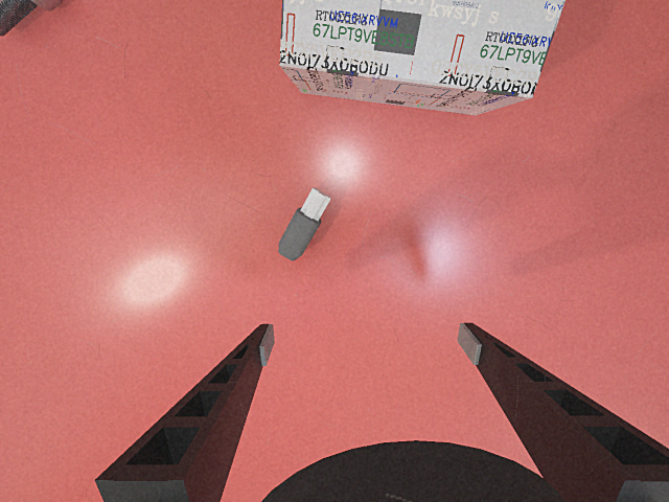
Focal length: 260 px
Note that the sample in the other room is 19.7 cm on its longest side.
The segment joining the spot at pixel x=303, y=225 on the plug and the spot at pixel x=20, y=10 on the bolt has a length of 16.8 cm.
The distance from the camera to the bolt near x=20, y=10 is 12.5 cm.
